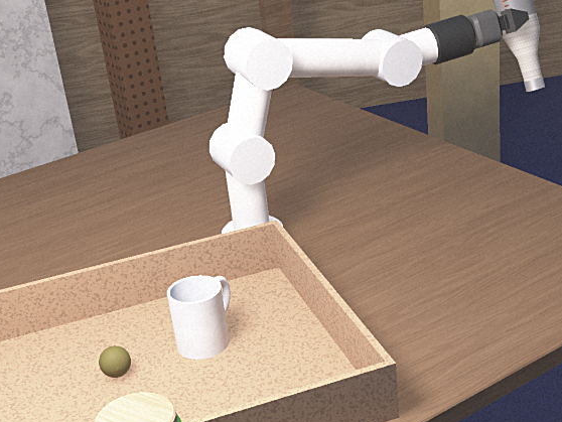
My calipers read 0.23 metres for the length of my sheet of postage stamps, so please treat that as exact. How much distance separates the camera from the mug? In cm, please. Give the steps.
Actual size: about 10.7 cm
Edge pixels: (198, 276), (198, 359)
Size in pixels = 359 - 276 = 83 px
Focal length: about 980 px
Distance = focal length * actual size / size in pixels = 980 * 10.7 / 83 = 126.3 cm
